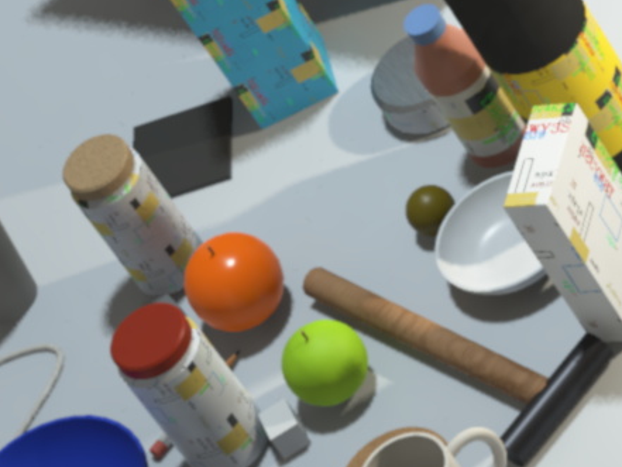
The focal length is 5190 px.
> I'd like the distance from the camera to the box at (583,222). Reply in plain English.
The camera is 3.81 metres from the box at (583,222).
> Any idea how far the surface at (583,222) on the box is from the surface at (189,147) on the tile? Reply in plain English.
About 0.51 metres.
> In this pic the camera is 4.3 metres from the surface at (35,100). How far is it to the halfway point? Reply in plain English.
That comes to 2.15 metres.
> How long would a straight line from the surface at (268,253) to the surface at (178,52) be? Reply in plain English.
I get 0.32 metres.
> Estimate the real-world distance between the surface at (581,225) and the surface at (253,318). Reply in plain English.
Straight line: 0.33 metres.
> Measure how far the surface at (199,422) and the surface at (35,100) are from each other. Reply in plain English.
0.51 metres
